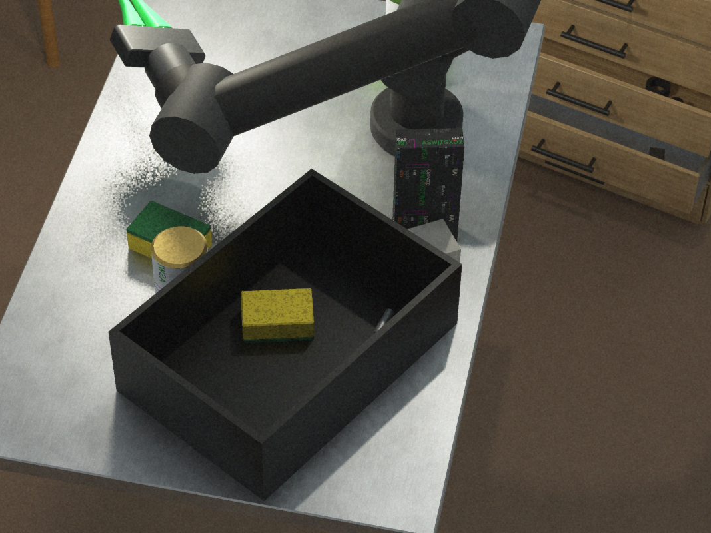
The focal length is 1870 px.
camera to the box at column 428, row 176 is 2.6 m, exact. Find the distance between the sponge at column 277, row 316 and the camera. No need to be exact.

2.6 m

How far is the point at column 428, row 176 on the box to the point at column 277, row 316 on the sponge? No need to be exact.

0.3 m

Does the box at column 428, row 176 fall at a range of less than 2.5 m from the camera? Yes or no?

no

